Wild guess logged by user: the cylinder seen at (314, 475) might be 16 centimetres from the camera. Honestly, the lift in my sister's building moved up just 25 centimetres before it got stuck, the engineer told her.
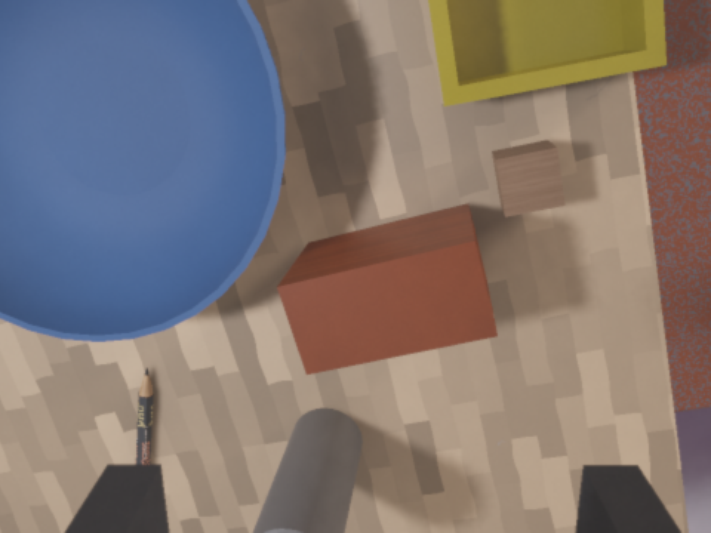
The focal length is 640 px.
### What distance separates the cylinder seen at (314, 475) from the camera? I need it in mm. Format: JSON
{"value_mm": 270}

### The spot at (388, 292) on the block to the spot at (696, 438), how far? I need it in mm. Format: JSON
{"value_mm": 686}

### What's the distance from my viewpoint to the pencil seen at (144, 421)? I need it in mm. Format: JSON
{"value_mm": 329}

